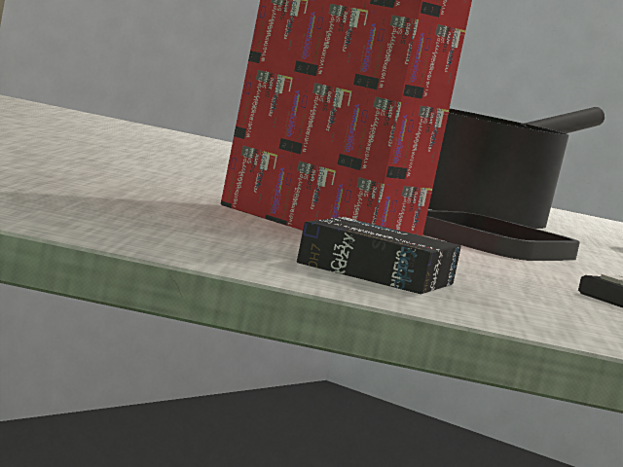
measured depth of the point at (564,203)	468 cm
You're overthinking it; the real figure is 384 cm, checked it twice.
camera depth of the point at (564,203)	384 cm
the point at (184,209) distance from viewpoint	94 cm
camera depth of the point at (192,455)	325 cm
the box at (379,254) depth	80 cm
